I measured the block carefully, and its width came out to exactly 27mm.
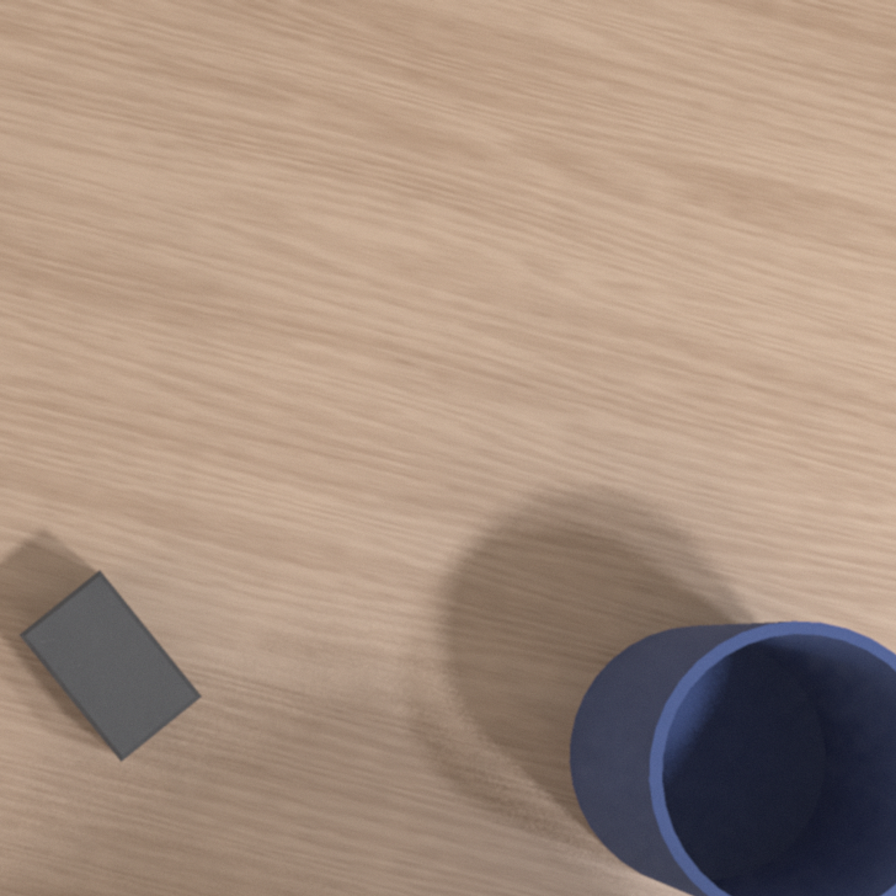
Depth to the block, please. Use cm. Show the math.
Real span = 2.7 cm (as stated)
Edge pixels: (70, 697), (150, 633)
Apparent span = sqrt((150 - 70)^2 + (697 - 633)^2) = 102 px
Focal length: about 2190 px
Distance from the camera = focal length * real span / apparent span = 2190 * 2.7 / 102 = 58.0 cm
